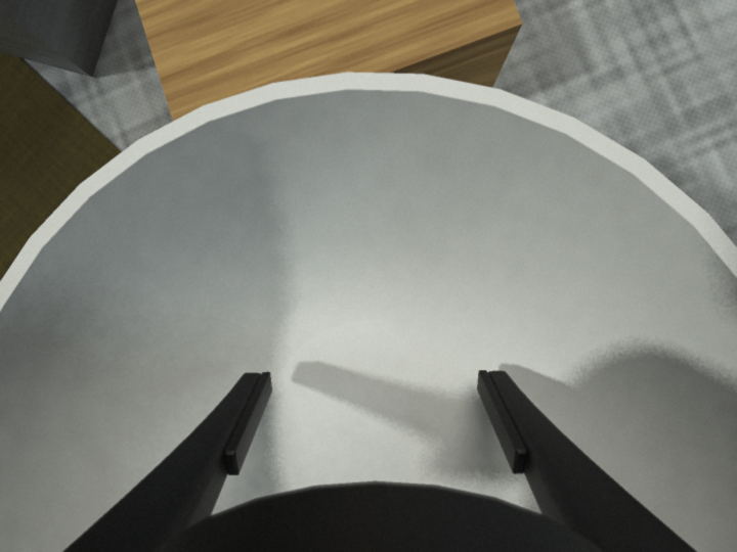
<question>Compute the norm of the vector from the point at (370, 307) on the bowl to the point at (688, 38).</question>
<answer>11.7 cm or so.</answer>
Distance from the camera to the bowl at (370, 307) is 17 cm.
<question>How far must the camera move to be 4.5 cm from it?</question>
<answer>Going by the figure you gave, it's 12.5 cm.</answer>
